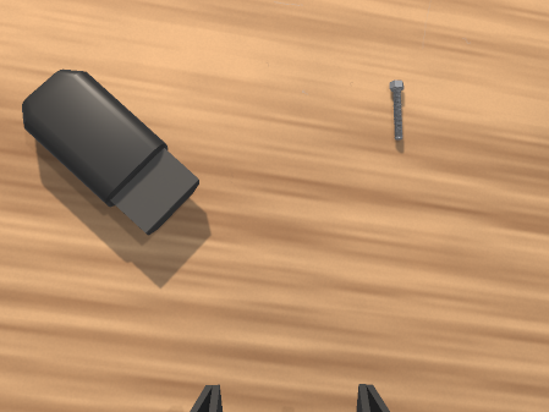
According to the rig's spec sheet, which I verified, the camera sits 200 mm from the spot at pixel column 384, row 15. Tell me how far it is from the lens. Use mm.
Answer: Depth: 200 mm.
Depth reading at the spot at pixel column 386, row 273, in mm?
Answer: That's 182 mm.
